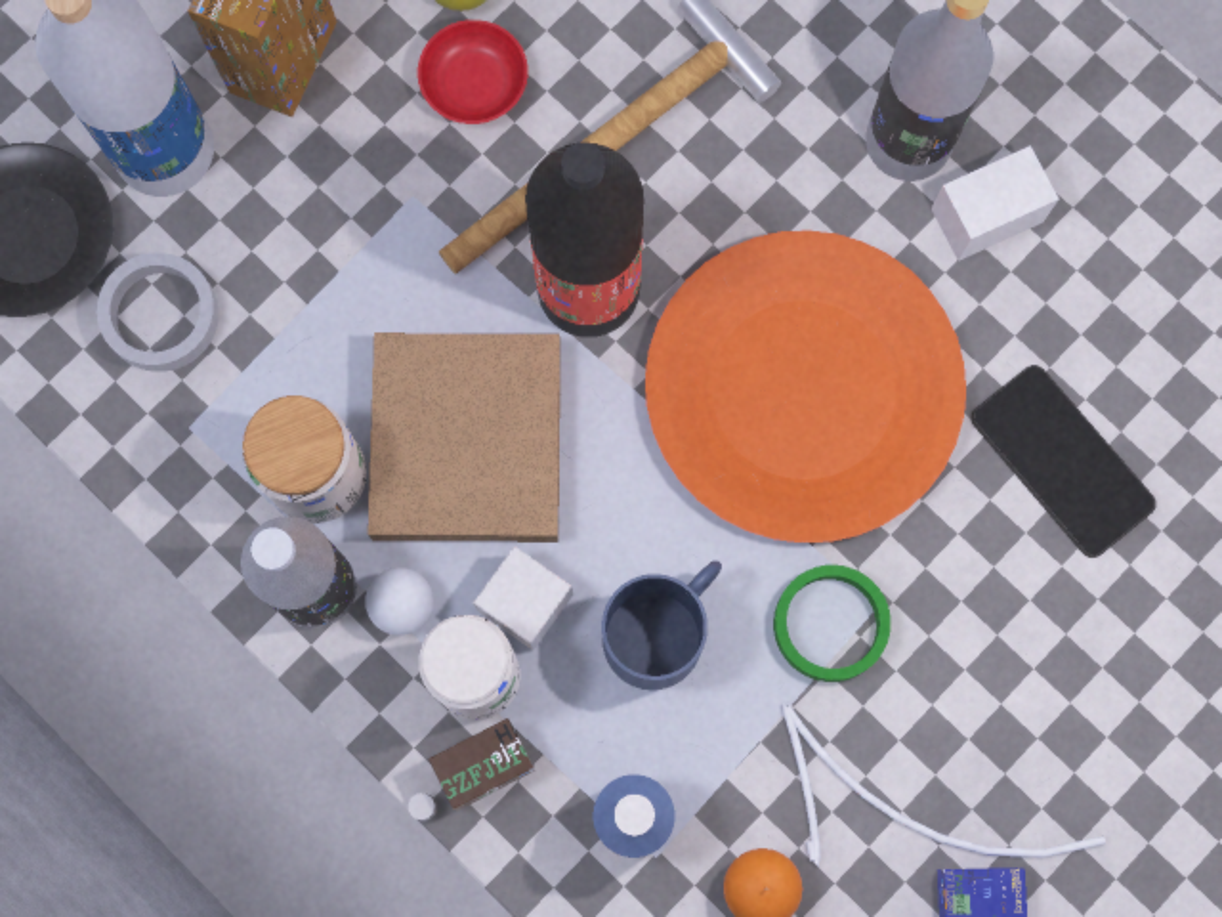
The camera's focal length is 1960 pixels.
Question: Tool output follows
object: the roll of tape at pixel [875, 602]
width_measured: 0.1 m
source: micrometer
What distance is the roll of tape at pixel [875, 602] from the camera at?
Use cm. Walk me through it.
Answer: True span = 10.0 cm, as given
Opposite edges: (774, 623), (890, 623)
Apparent span = 890 - 774 = 116 px
Distance = focal length · true span / apparent span = 1960 · 10.0 / 116 = 169.0 cm
